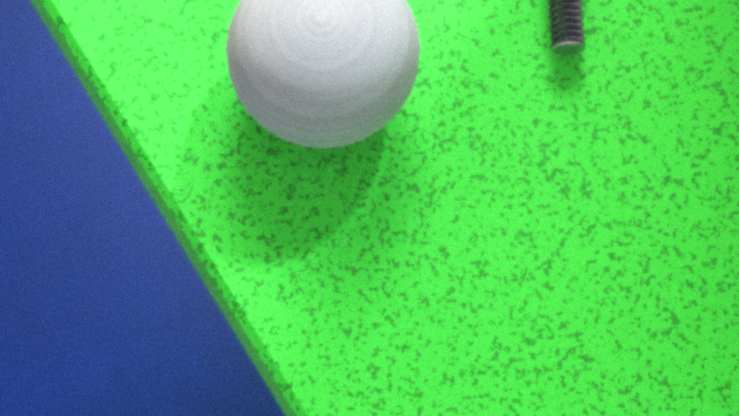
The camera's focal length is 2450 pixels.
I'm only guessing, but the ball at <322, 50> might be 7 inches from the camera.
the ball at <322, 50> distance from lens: 20.5 inches
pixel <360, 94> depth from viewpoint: 20.6 inches
